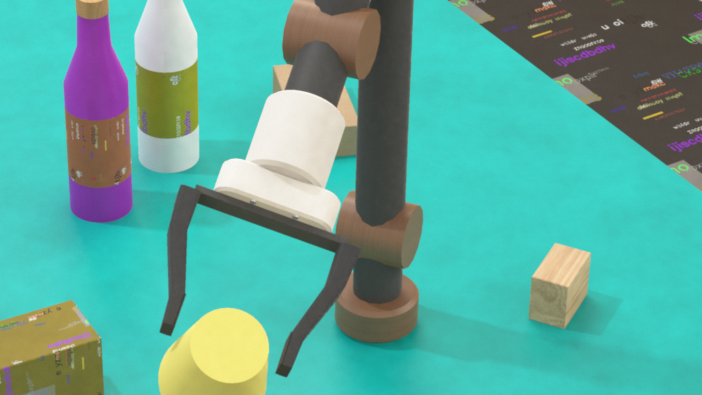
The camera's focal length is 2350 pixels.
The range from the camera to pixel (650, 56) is 3.9 m.
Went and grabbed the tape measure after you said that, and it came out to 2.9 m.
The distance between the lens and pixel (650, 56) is 2.9 m.
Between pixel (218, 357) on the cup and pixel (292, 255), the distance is 0.4 m.
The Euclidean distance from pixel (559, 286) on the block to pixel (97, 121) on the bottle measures 0.3 m.
